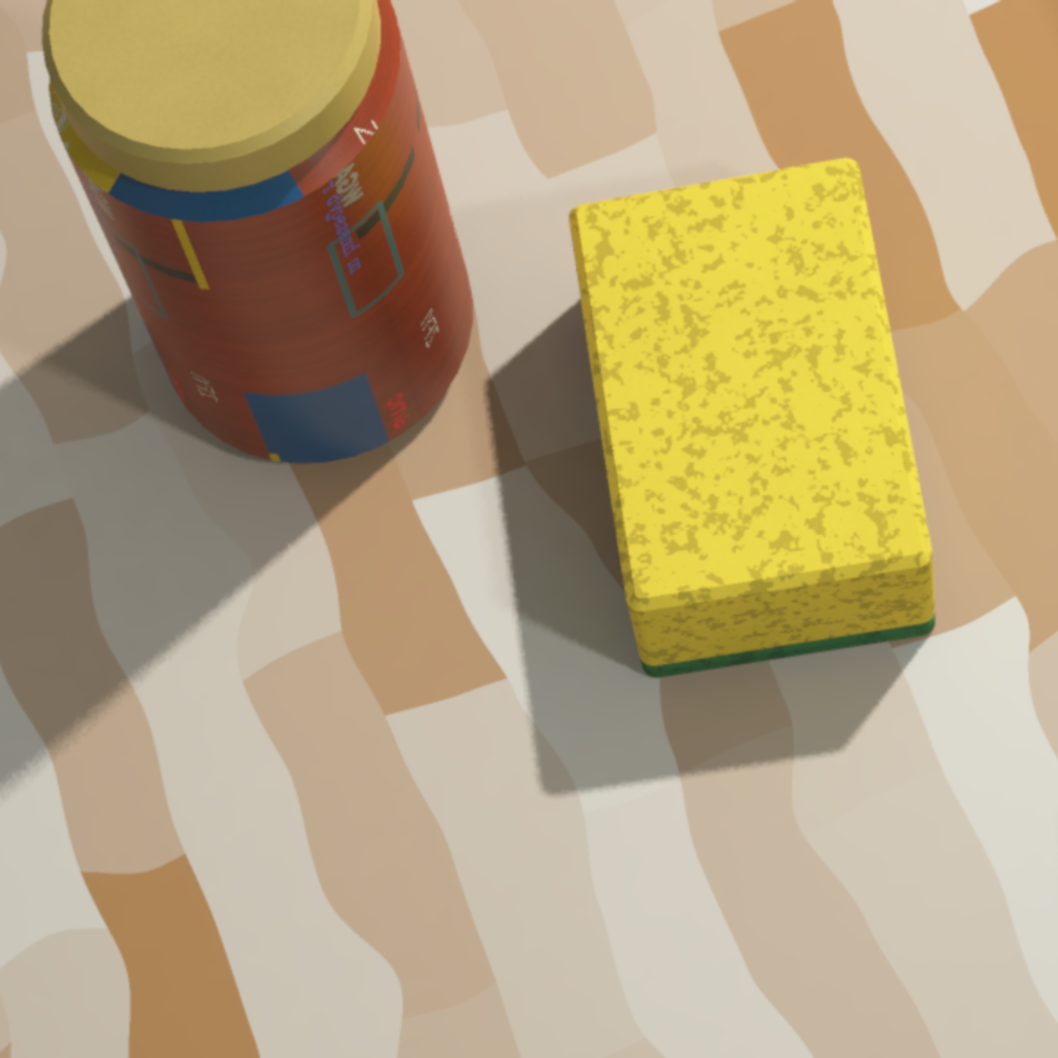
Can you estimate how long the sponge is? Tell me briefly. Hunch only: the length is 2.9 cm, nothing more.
Around 10.1 cm, longest side.
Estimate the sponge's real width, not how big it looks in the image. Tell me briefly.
6.1 cm wide.
